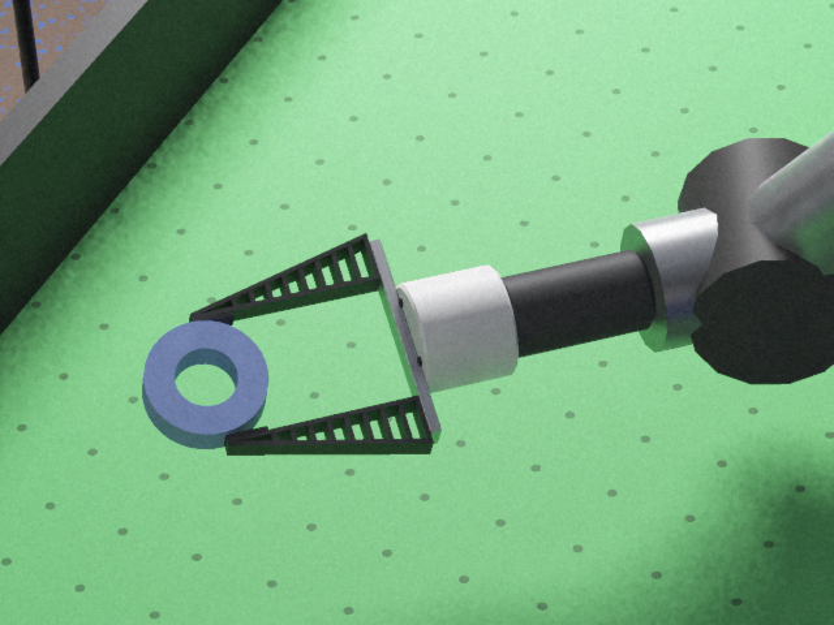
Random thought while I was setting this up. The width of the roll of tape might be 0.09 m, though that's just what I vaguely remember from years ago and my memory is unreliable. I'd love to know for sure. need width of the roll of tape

About 0.06 m

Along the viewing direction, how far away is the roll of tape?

About 1.66 m

